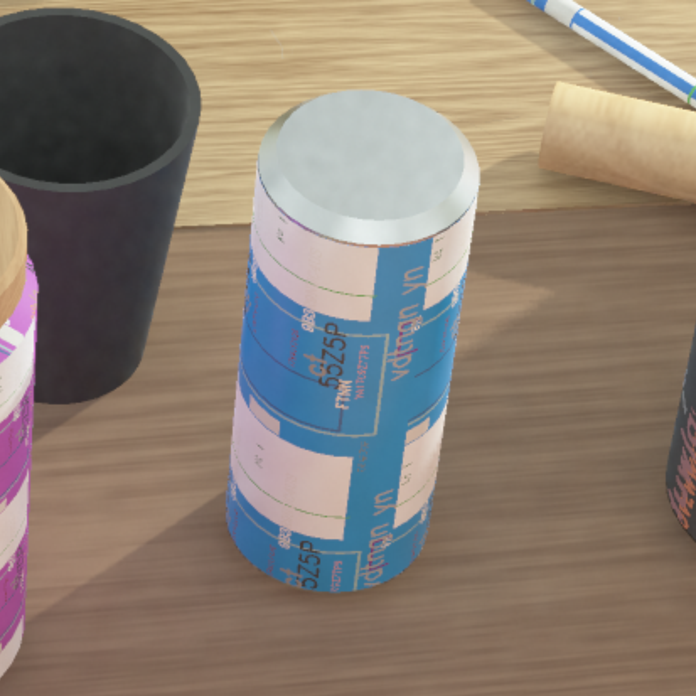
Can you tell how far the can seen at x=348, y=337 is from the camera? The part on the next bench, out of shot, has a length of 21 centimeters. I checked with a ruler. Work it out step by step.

Physical size ≈ 5.2 cm
Endpoints: (242, 330), (453, 353)
Size in the image = sqrt((453 - 242)^2 + (353 - 330)^2) = 212 px
Focal length ≈ 4190 px
Distance from the camera = focal length * physical size / size in the image = 4190 * 5.2 / 212 = 102.8 cm
